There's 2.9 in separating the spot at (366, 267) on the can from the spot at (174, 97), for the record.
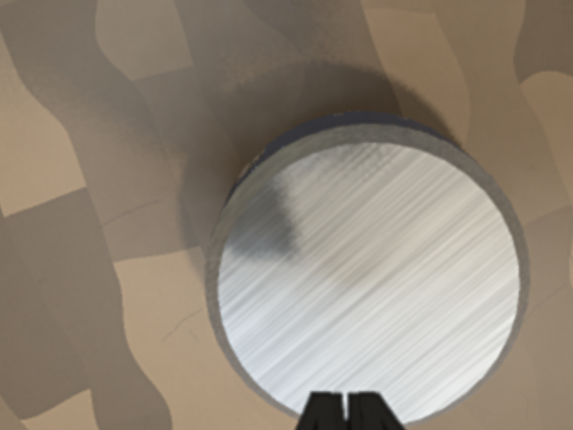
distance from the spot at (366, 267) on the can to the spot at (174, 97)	2.9 in
